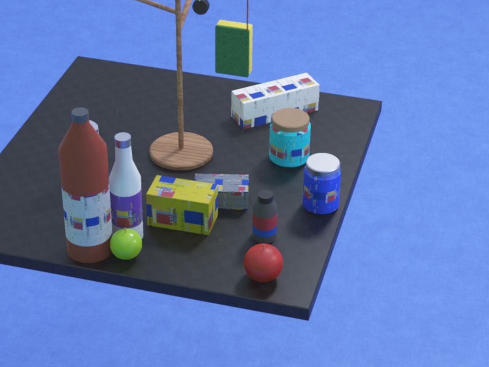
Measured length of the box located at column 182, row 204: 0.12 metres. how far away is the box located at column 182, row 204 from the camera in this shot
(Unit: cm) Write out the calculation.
Physical span = 12.0 cm (your figure)
Edges: (146, 199), (217, 210)
Span in pixels = √((217 − 146)² + (210 − 199)²) = 72 px
Focal length ≈ 1230 px
Distance from the camera = focal length × physical span ÷ span in pixels = 1230 × 12.0 ÷ 72 = 205.0 cm
